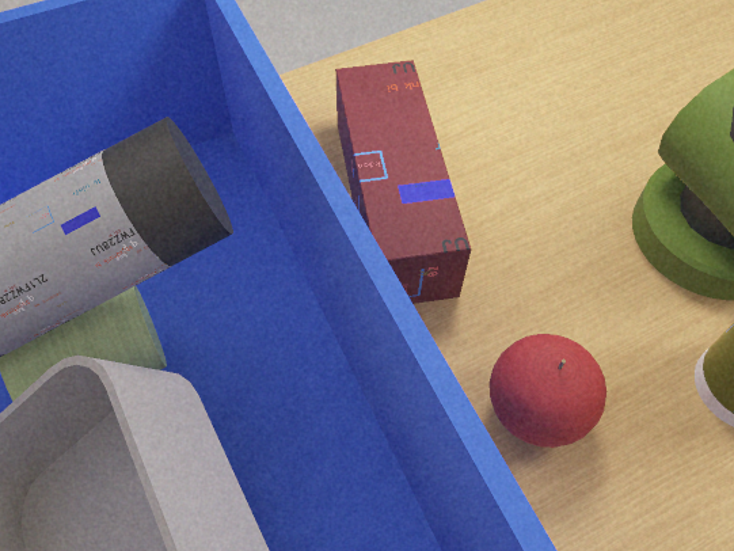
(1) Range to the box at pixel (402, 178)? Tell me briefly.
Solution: Its depth is about 523 mm.
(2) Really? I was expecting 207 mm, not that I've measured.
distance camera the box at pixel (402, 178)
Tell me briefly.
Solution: Roughly 523 mm from the viewpoint.
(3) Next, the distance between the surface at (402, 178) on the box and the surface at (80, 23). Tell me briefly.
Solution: About 261 mm, straight-line.
